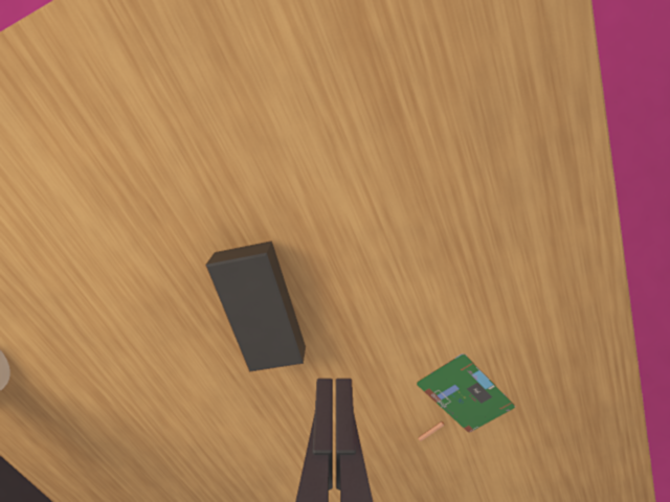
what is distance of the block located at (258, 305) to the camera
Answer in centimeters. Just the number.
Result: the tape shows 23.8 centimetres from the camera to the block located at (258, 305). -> 23.8
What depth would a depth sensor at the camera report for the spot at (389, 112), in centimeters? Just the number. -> 20.7
